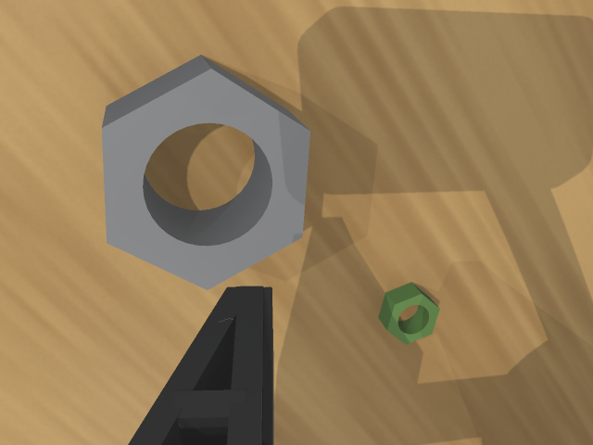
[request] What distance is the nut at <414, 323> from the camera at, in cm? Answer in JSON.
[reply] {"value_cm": 16.7}
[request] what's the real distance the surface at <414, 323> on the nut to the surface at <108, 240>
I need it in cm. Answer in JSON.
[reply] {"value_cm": 8.4}
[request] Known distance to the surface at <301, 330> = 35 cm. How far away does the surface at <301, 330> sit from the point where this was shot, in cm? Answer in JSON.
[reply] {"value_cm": 35}
